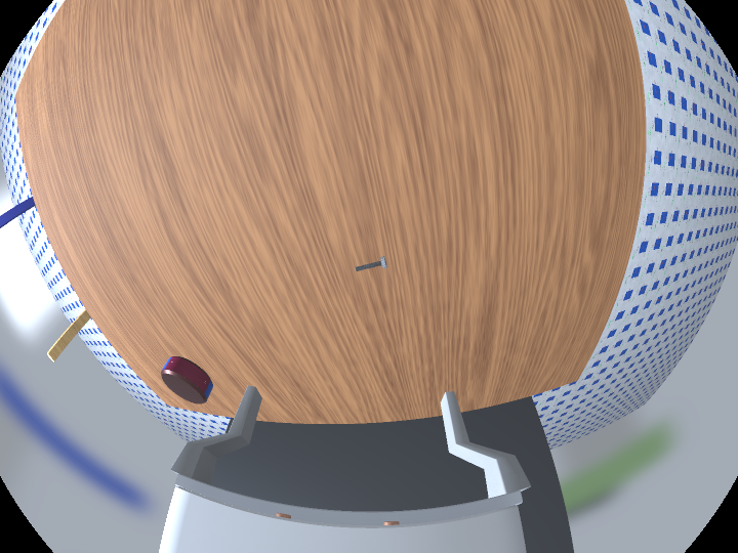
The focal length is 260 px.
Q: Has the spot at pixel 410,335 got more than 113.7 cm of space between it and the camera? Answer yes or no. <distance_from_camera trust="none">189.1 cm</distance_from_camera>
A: no
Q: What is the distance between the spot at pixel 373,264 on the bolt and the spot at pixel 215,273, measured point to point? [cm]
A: 15.2
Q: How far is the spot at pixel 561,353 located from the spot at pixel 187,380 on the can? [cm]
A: 50.8
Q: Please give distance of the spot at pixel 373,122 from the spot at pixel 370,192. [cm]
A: 4.9
